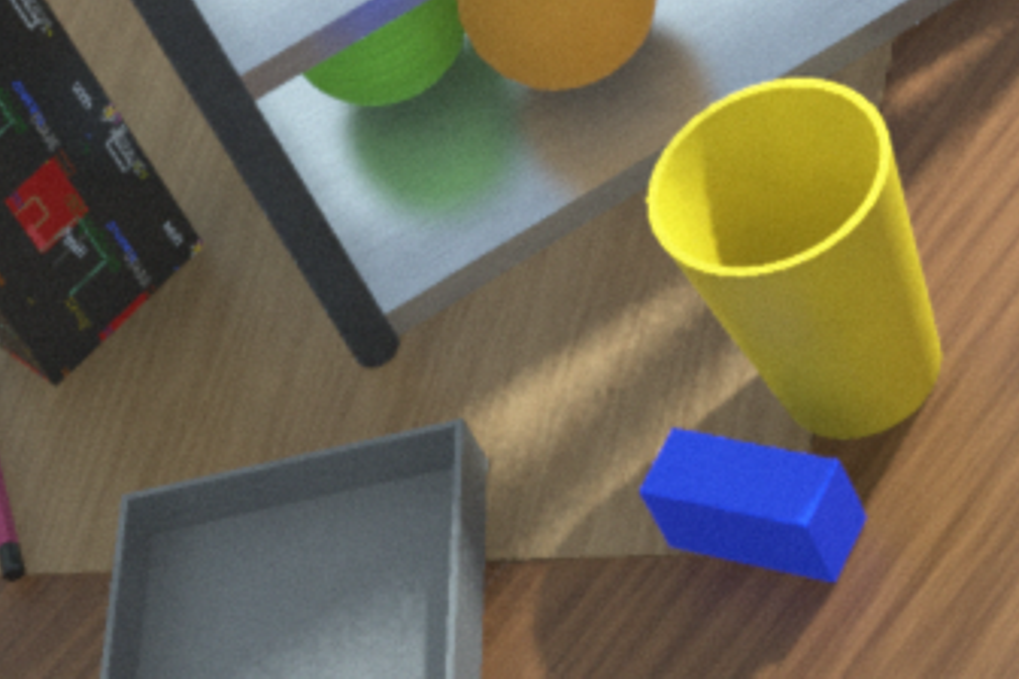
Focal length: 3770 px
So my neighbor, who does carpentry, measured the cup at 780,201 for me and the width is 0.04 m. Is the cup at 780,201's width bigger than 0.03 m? Yes.
